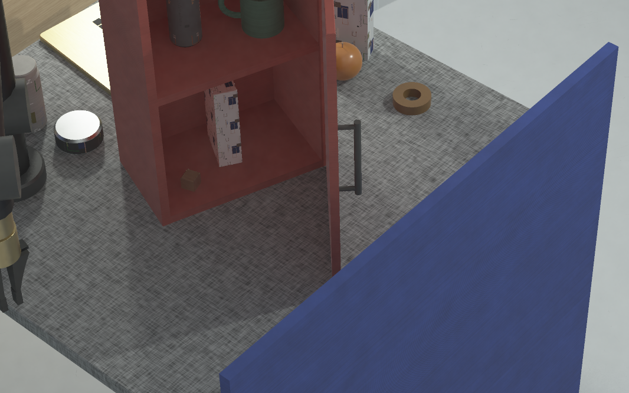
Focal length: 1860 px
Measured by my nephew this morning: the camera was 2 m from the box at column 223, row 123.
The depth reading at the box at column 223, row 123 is 2 m.
